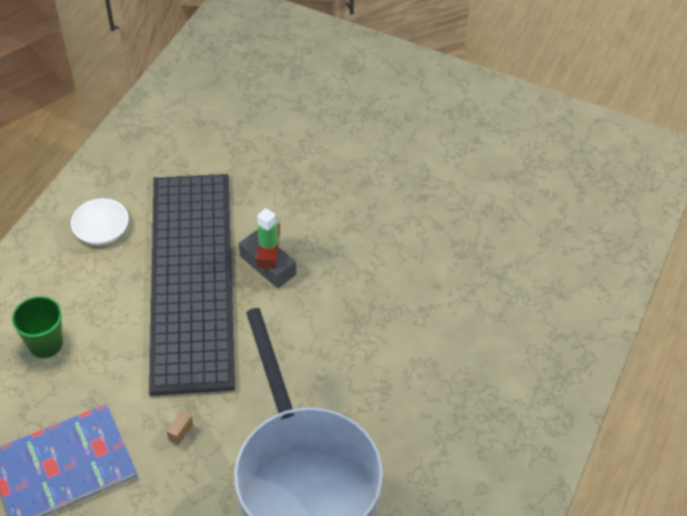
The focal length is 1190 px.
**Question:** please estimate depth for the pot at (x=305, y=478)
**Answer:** The camera is 1.74 m from the pot at (x=305, y=478).

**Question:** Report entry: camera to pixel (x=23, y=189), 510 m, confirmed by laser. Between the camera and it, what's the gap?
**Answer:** Roughly 3.08 m. The 510 m figure must have the wrong number or unit.

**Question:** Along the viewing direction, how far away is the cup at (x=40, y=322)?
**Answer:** The depth is 1.88 m.

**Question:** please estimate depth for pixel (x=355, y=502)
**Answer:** 1.72 m from the camera.

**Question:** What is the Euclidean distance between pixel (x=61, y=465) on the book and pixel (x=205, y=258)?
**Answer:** approx 0.42 m

